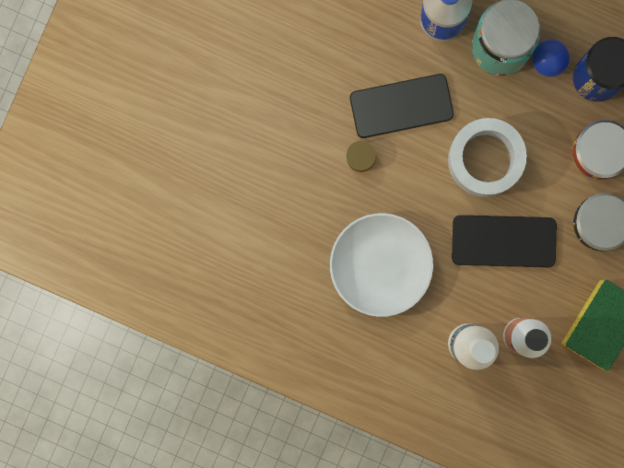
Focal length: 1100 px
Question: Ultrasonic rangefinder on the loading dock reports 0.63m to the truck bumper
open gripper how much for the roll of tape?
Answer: 0.12m

